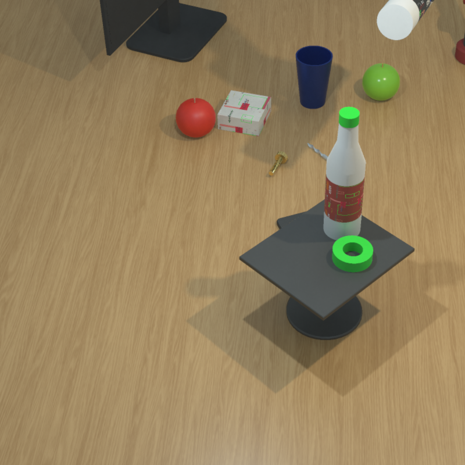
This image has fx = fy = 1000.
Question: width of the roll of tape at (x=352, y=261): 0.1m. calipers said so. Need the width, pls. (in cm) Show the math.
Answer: Actual size ≈ 10.0 cm, as given
So the width is 10.0 cm.
